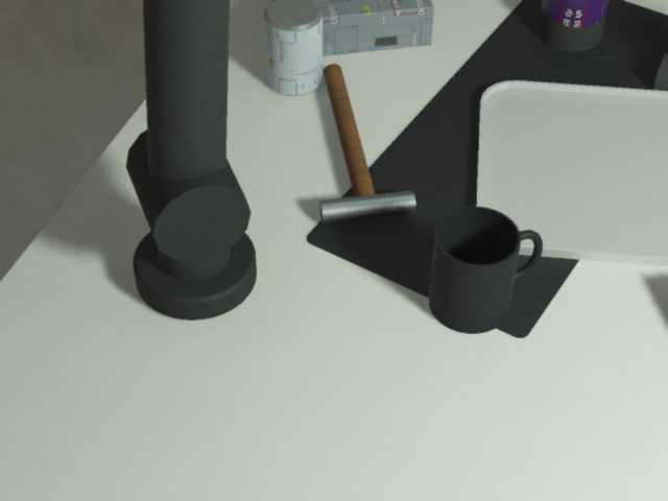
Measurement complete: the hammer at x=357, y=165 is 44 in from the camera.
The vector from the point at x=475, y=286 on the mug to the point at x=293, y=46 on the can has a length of 13.2 in.
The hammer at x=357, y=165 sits 44 in from the camera.
